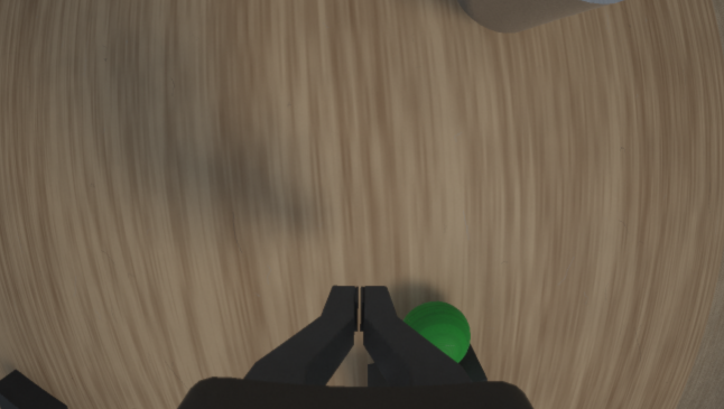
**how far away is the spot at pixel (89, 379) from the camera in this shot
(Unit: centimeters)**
23.8 centimeters

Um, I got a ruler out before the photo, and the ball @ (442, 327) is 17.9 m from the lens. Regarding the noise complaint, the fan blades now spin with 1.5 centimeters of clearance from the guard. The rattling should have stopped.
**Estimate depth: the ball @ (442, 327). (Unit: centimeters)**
It looks closer to 17.9 centimeters, so I'd double-check that 17.9 m.

